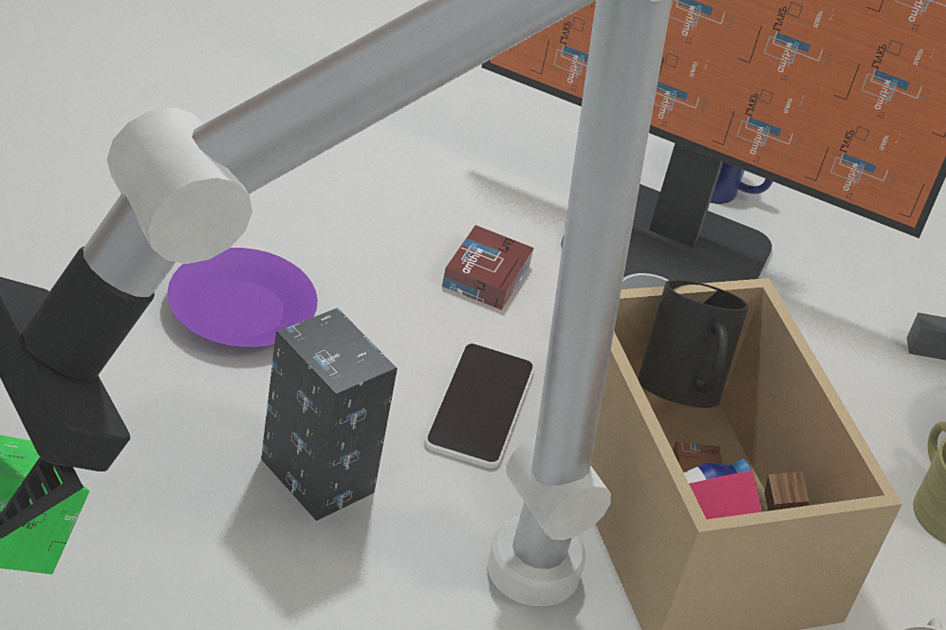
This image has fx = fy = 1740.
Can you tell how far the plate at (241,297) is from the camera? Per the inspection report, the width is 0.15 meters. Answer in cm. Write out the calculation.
Physical span: about 15.0 cm, as given
Edge pixels: (168, 297), (316, 297)
Span in the image = 316 - 168 = 148 px
Distance = focal length * physical span / span in the image = 1740 * 15.0 / 148 = 176.4 cm
